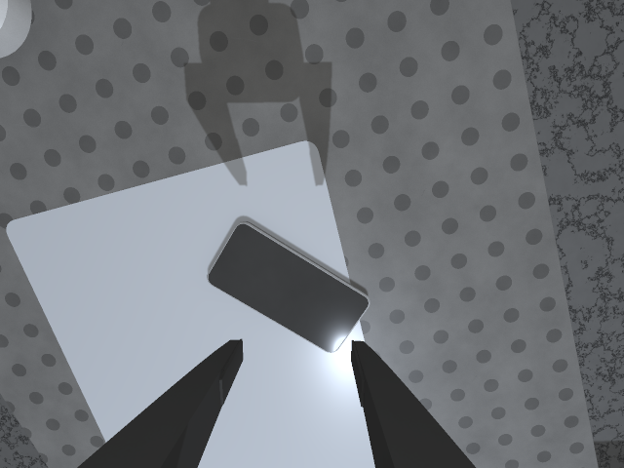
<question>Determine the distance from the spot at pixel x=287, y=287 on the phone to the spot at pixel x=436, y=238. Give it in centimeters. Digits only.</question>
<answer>16</answer>
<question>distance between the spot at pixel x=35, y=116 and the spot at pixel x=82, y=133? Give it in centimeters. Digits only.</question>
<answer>4.5</answer>
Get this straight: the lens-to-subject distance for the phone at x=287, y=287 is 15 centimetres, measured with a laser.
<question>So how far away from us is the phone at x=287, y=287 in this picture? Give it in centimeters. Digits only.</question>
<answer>15</answer>
